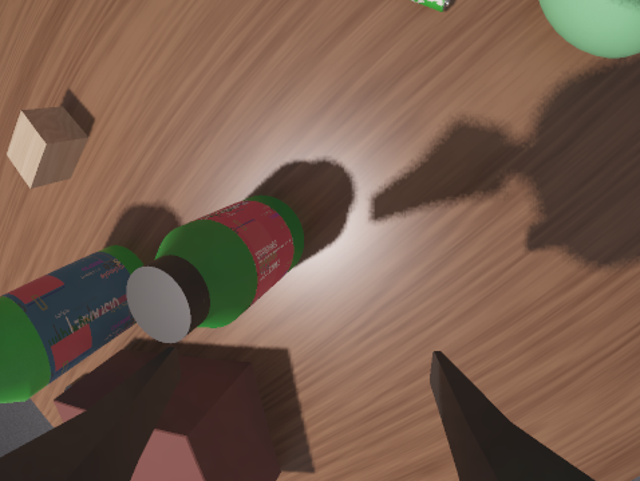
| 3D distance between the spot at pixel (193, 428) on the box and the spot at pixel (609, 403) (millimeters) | 227 |
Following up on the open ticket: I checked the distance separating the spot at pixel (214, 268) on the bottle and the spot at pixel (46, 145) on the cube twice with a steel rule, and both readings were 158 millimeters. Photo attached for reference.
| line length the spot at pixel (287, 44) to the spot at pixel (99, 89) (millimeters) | 132 |
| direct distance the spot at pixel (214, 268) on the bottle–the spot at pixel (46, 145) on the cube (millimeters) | 158 |
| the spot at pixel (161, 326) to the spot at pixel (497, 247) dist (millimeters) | 151 |
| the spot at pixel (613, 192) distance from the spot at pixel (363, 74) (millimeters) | 130 |
